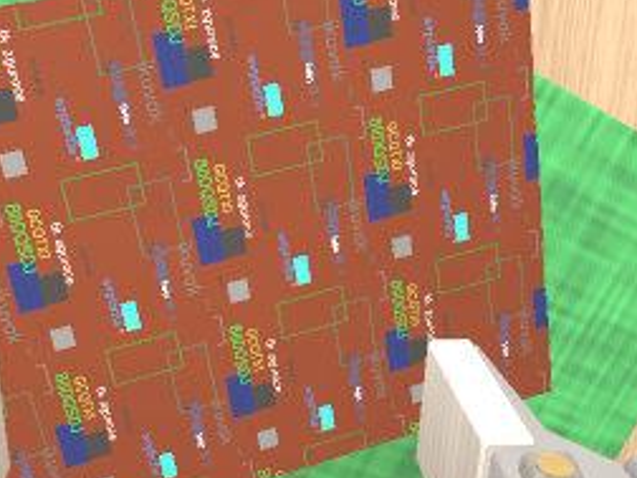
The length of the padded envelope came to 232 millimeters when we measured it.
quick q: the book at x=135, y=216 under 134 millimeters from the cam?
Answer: nope
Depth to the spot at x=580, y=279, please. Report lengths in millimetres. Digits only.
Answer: 274
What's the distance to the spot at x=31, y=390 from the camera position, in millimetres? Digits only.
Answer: 197
